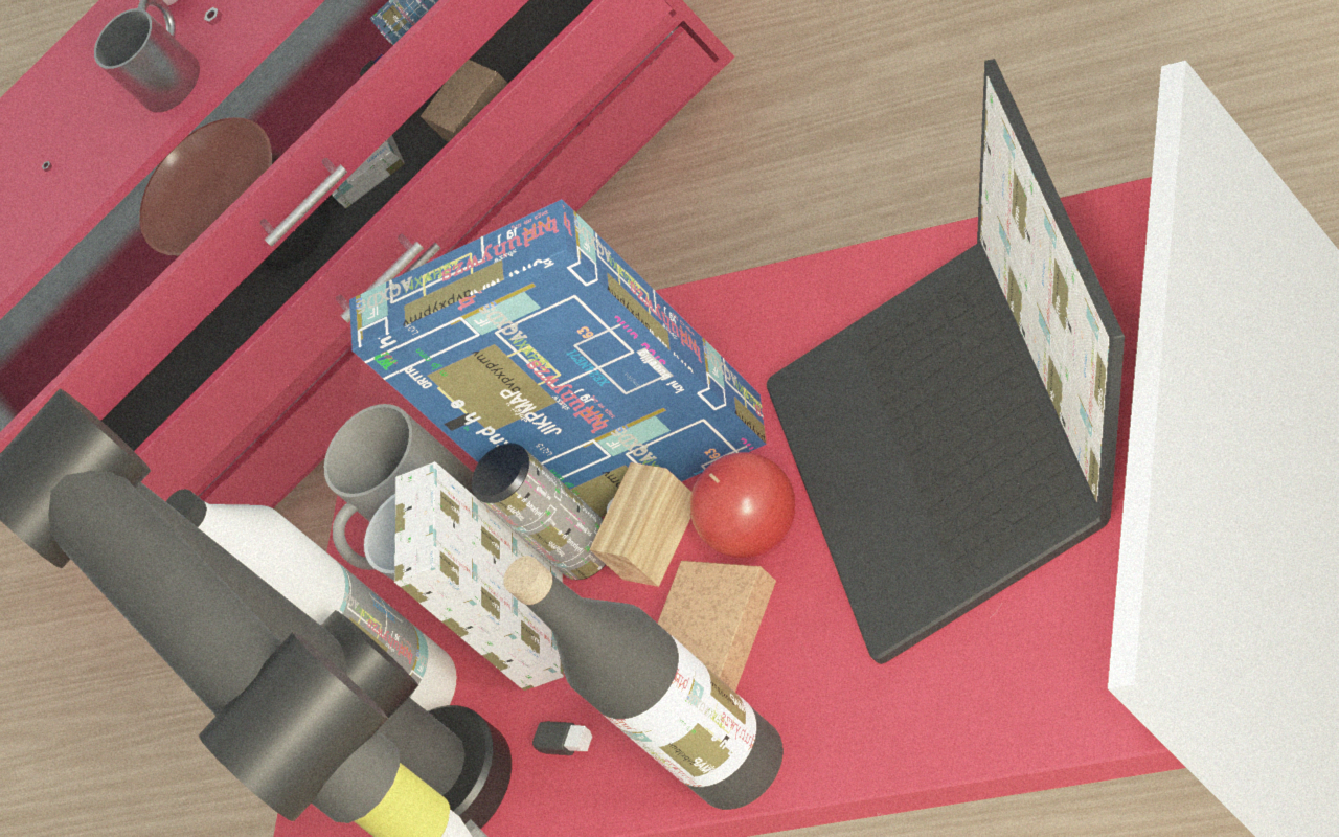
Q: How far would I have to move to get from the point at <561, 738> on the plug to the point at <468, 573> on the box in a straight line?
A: Approximately 0.15 m.
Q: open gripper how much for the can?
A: Somewhere near 0.05 m.
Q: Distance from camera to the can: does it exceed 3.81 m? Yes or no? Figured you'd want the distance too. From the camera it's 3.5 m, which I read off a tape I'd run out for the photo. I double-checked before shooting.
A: No.
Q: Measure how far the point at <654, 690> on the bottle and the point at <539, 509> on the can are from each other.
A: 0.29 m
